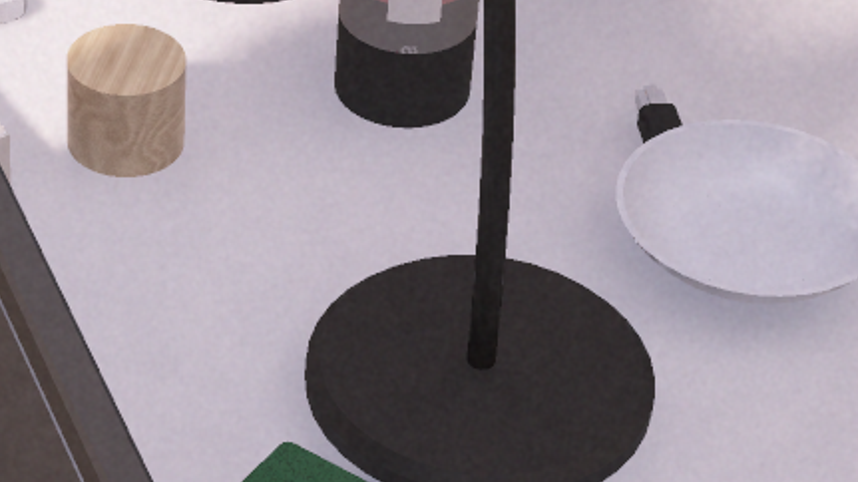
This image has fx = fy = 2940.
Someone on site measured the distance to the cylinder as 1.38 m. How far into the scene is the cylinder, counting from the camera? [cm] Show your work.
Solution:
Depth = 138.0 cm (your figure)
No estimate is needed, so the answer is 138.0 cm.
